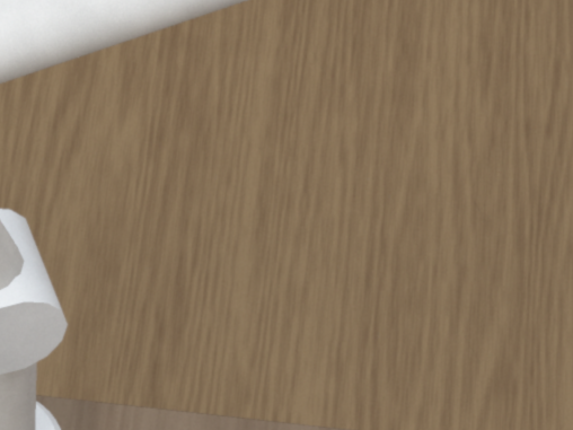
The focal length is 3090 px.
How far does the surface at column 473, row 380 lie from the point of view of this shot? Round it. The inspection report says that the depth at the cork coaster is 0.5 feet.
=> 9 feet
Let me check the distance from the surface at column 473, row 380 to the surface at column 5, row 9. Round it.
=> 5 feet
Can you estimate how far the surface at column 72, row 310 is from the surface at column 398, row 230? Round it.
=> 1 foot
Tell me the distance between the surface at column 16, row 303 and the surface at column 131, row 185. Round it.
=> 4 feet
